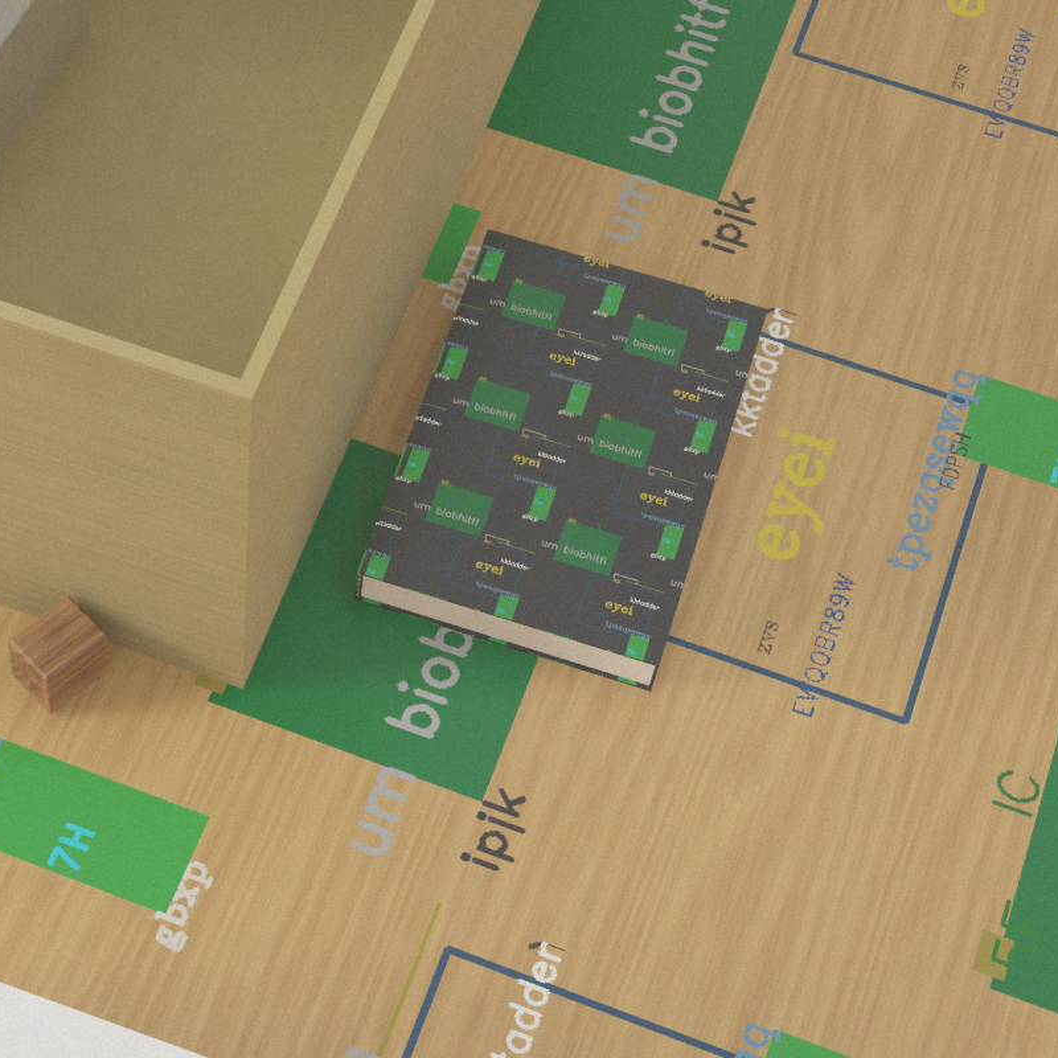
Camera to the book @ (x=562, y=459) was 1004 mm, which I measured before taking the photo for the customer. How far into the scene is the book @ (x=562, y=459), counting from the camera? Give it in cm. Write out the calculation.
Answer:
Distance = 100.4 cm (your figure)
Answer: 100.4 cm
